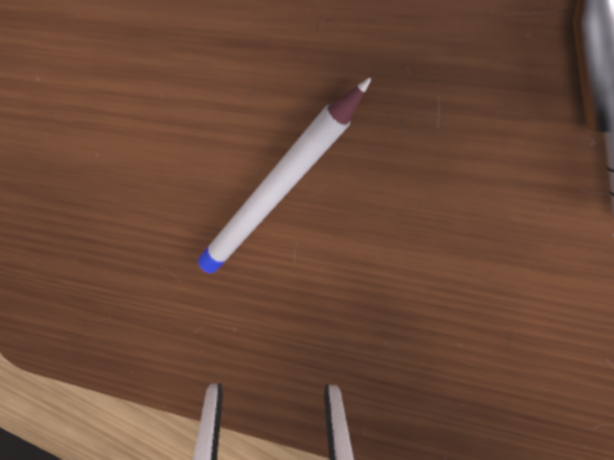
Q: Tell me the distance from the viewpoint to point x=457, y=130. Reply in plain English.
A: The distance between the lens and point x=457, y=130 is 5.3 inches.
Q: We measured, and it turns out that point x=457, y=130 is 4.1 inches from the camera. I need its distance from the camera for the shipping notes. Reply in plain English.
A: Relative to the camera, point x=457, y=130 sits at a depth of 4.1 inches.
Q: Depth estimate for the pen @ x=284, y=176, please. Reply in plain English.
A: The scene depth at the pen @ x=284, y=176 is 4.5 inches.
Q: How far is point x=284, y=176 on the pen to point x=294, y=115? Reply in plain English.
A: The Euclidean distance from point x=284, y=176 on the pen to point x=294, y=115 measures 0.6 inches.
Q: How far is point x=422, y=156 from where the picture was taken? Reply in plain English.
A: The camera is separated from point x=422, y=156 by 4.3 inches.
